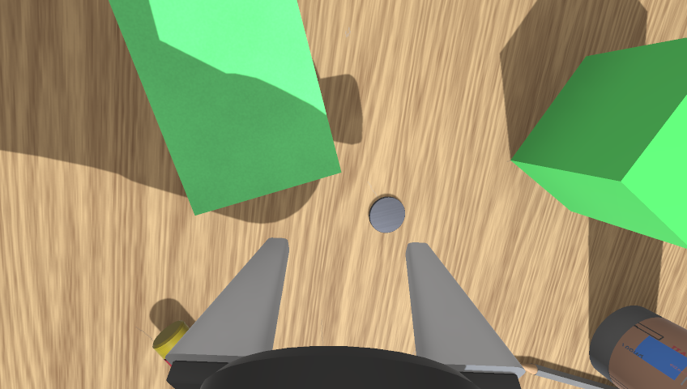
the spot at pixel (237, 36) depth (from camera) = 10.4 cm
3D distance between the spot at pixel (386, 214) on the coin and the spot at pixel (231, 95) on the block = 10.5 cm
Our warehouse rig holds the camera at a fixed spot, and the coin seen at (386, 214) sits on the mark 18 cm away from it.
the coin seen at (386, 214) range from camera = 18 cm
